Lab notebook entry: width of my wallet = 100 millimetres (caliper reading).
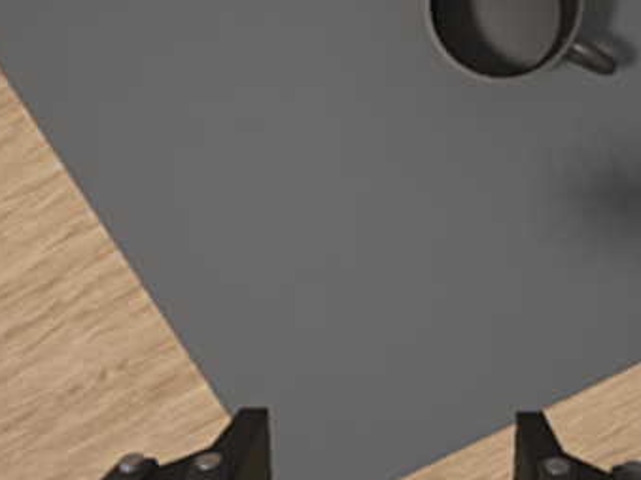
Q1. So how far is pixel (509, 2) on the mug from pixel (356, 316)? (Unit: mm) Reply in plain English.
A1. As the crow flies, pixel (509, 2) on the mug to pixel (356, 316) is 258 millimetres.

